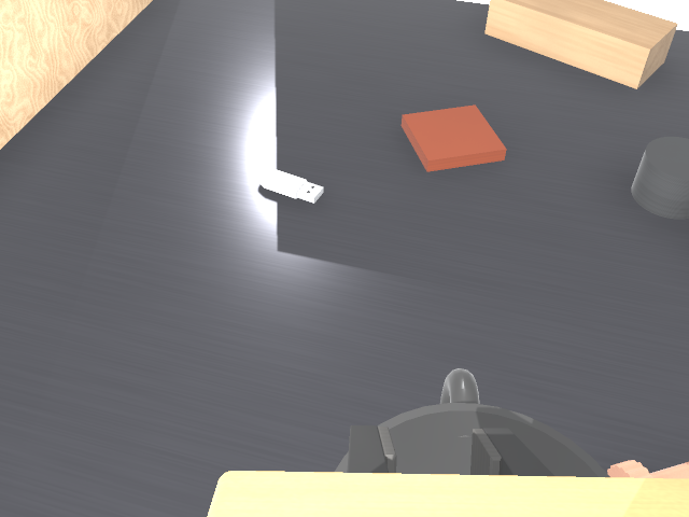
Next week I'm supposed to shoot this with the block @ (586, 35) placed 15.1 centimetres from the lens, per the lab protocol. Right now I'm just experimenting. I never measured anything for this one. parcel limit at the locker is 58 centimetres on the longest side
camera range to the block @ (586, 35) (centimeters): 55.9
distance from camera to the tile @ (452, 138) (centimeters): 49.2
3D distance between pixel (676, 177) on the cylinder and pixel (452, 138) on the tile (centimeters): 13.7
